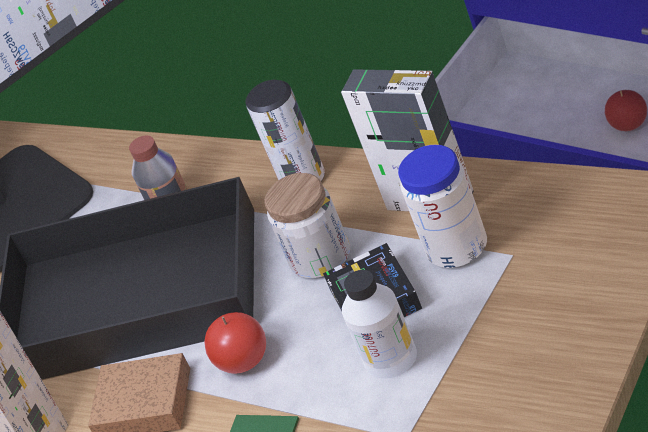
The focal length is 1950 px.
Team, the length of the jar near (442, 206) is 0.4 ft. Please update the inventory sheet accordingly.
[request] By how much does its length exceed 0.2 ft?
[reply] 0.2 ft.
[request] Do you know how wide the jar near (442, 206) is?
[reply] ~0.2 ft.
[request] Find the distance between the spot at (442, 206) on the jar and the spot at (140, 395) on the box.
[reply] ~1.1 ft.
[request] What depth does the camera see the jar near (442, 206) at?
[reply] ~6 ft.
